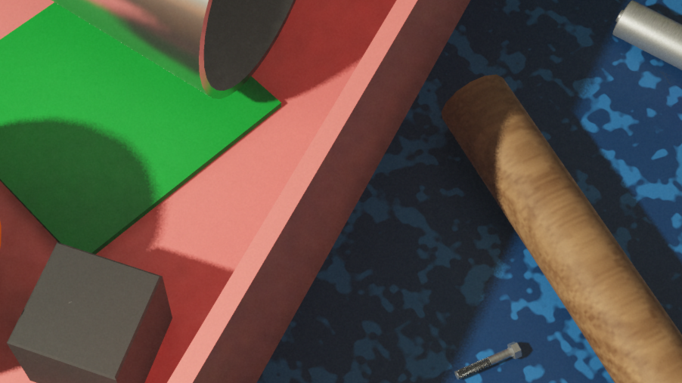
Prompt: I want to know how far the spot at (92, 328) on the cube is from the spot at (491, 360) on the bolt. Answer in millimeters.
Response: 124 mm.

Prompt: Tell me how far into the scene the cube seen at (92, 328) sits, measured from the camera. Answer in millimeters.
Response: 317 mm.

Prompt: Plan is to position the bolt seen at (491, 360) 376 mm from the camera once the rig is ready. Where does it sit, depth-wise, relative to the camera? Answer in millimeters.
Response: 352 mm.

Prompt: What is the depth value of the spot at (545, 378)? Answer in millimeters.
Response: 354 mm.

